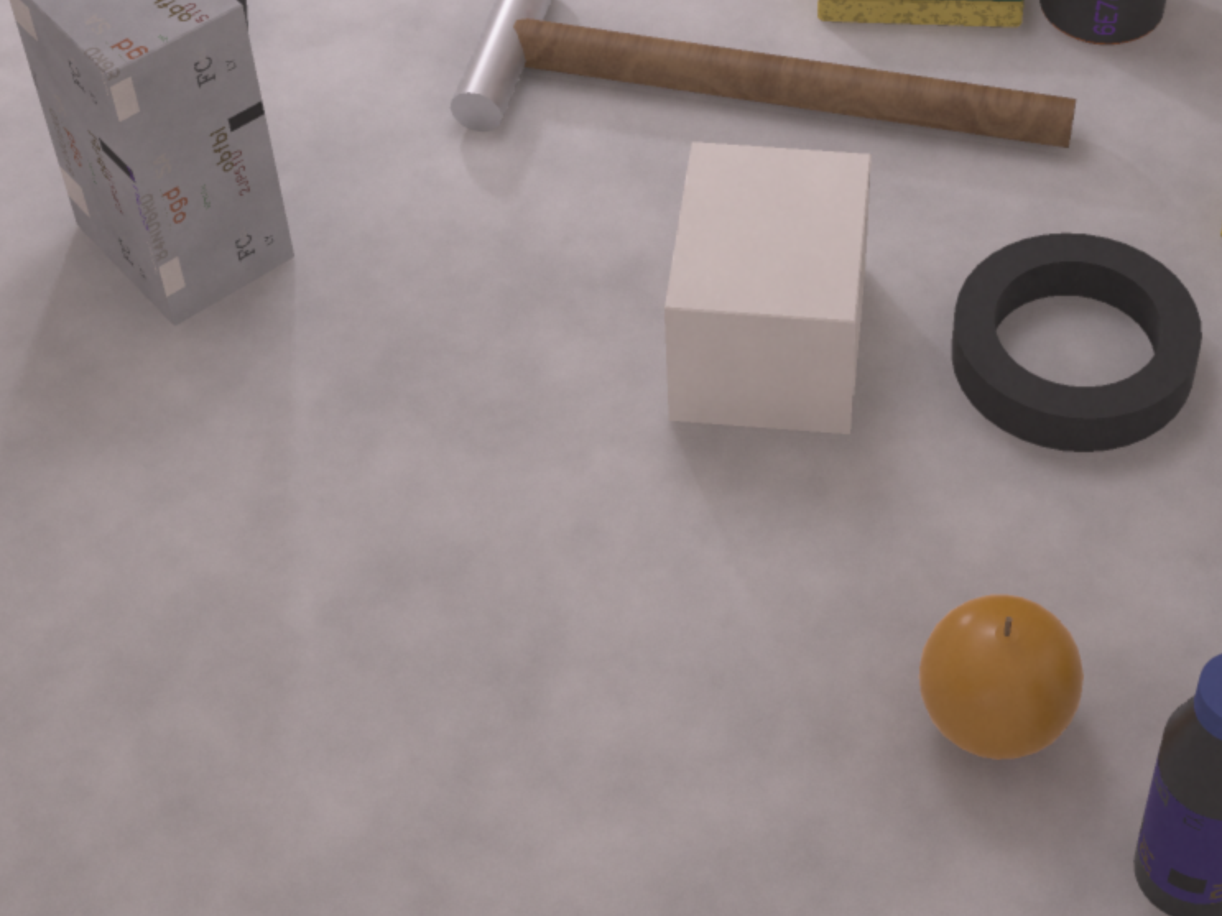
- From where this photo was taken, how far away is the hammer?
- 120.8 centimetres.
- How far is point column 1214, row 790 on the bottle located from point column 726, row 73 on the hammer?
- 49 centimetres.
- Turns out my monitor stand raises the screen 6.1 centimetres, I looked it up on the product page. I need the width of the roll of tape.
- 11 centimetres.
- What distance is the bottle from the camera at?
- 85.2 centimetres.
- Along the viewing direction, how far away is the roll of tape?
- 106.1 centimetres.
